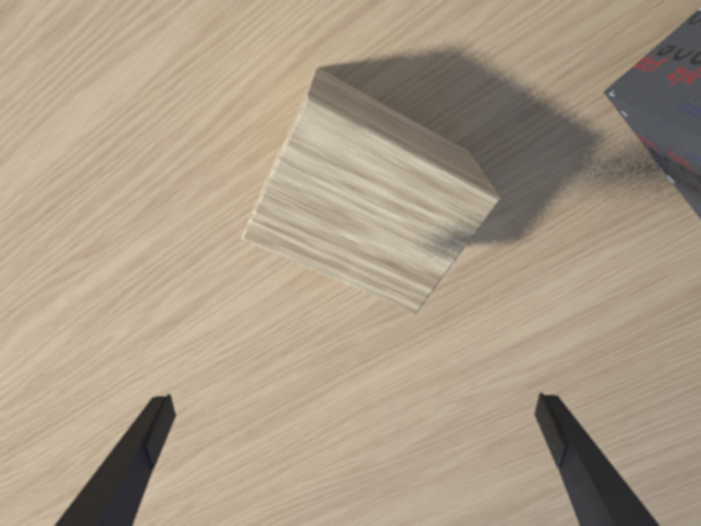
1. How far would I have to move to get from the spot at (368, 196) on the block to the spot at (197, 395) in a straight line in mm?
~183mm
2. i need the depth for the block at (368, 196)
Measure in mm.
~162mm
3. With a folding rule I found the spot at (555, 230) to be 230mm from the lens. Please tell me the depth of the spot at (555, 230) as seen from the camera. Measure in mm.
230mm
